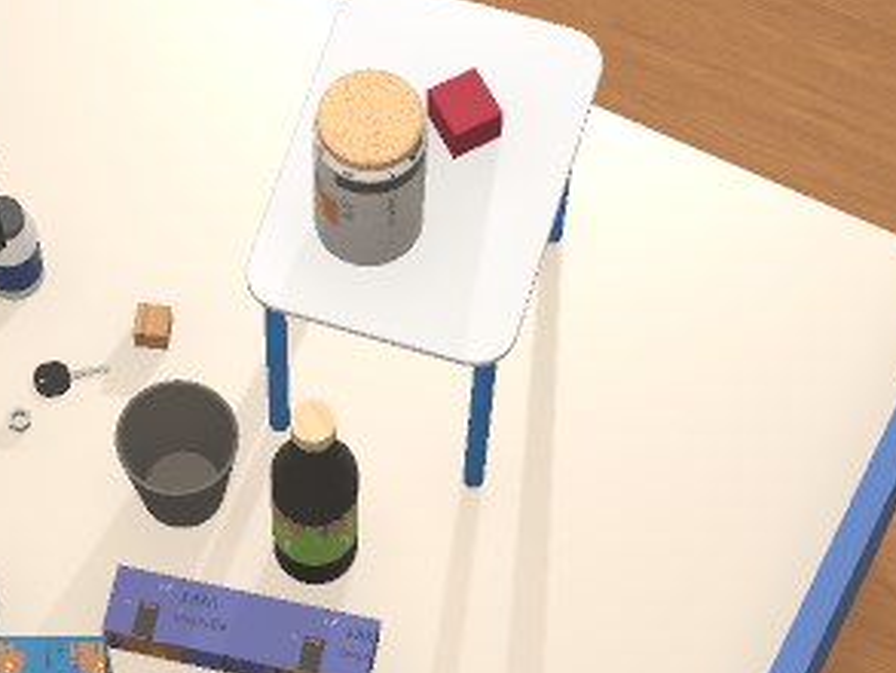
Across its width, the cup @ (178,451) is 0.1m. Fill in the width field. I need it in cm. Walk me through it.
Real size = 10.0 cm (your figure)
There's nothing to calculate: the width is 10.0 cm.
